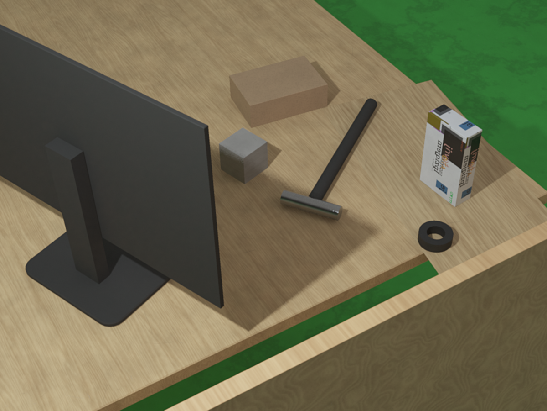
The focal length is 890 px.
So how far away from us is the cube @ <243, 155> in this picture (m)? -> about 1.63 m
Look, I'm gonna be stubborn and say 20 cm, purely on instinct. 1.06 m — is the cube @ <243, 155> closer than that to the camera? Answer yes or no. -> no
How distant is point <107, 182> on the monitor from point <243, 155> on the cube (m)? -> about 0.37 m
